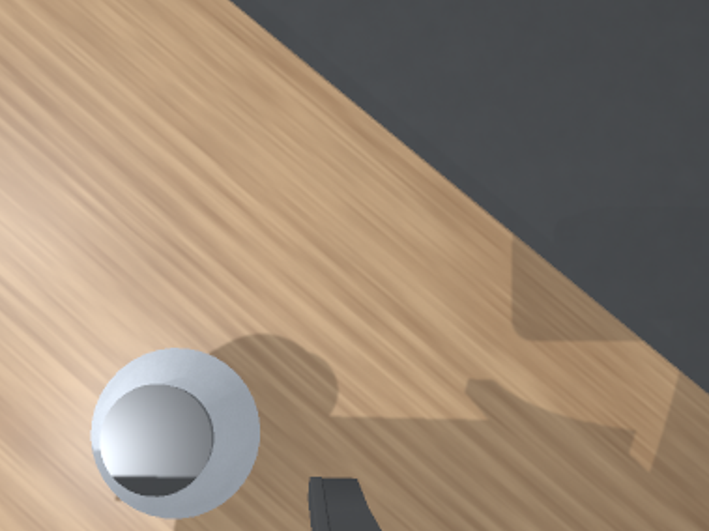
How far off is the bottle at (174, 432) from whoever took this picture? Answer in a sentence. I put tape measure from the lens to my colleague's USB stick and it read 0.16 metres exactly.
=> The camera is 0.167 metres from the bottle at (174, 432).
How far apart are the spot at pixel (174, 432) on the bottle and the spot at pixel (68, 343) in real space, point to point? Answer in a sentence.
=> It's about 0.183 metres.
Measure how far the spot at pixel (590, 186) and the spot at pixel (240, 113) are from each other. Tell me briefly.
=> ~1.149 metres
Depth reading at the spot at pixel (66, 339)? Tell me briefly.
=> Approximately 0.321 metres.
